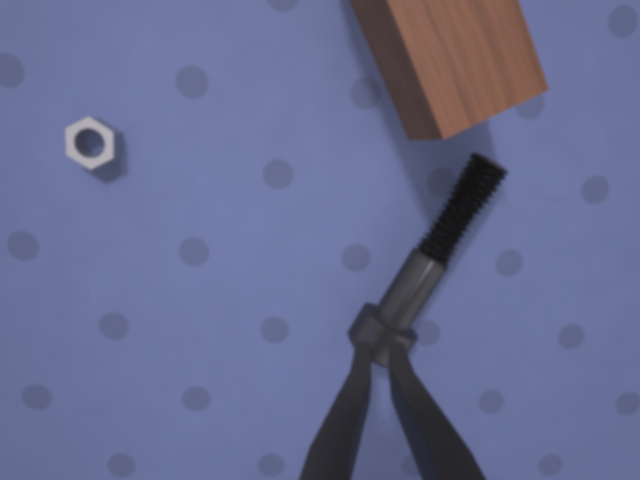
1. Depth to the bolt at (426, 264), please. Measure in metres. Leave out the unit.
0.158
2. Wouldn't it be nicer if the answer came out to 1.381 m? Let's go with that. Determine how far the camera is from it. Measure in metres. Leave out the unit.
0.158
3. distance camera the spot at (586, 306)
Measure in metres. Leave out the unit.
0.182
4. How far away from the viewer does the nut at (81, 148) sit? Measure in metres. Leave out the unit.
0.164
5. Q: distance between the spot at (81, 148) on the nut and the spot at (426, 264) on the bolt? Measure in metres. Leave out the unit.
0.132
